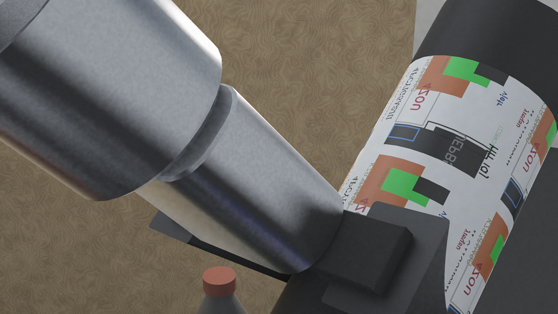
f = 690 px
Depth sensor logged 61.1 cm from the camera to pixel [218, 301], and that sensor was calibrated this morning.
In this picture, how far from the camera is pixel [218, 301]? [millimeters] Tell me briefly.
Measured from the camera, pixel [218, 301] is 611 millimetres away.
